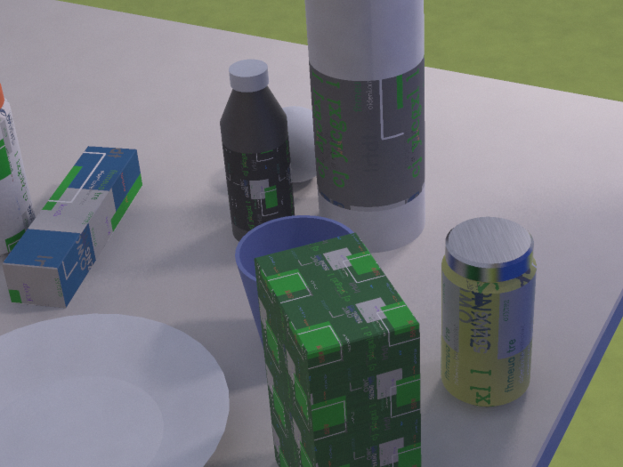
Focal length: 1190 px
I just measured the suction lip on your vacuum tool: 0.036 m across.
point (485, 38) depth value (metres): 3.229
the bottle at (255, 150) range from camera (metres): 0.925
